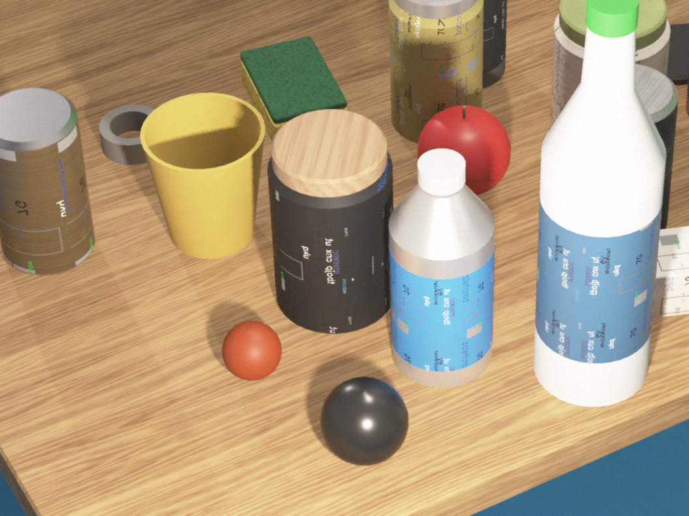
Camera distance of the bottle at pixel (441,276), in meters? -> Its depth is about 1.4 meters.
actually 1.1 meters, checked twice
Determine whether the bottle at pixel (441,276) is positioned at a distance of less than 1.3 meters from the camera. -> yes
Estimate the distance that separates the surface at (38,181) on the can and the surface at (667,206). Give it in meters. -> I get 0.3 meters.
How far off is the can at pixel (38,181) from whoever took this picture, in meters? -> The depth is 1.2 meters.
